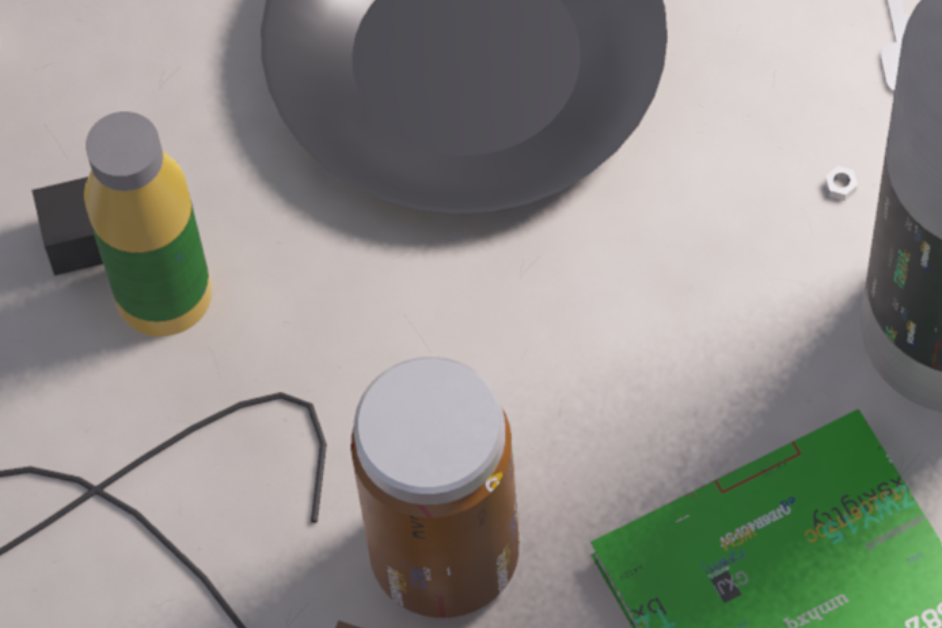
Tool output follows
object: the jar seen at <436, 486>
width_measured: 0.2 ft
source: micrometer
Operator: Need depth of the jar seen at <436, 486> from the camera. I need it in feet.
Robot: 4.2 ft
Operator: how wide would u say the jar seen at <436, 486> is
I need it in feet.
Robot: 0.2 ft
